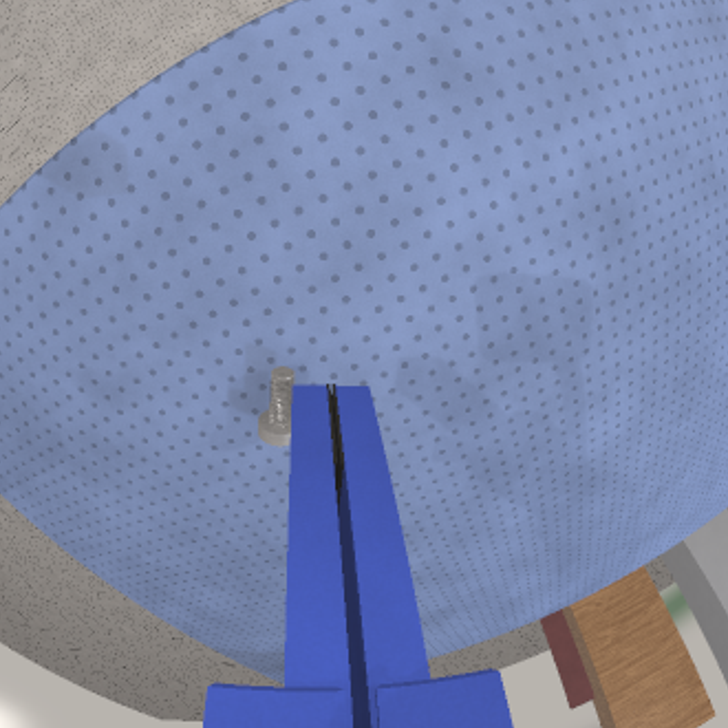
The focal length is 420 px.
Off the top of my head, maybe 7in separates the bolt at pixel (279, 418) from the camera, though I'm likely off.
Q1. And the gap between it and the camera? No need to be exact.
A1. 8in.

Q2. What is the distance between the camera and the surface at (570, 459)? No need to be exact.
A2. 12in.

